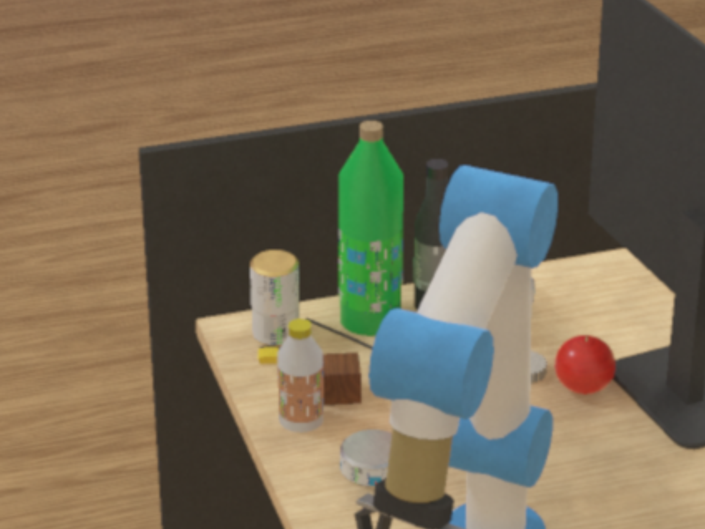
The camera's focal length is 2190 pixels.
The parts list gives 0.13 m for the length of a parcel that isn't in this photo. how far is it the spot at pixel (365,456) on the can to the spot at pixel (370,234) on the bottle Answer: roughly 0.36 m
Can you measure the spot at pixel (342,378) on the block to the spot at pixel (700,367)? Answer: roughly 0.48 m
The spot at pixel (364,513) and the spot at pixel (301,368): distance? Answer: roughly 0.51 m
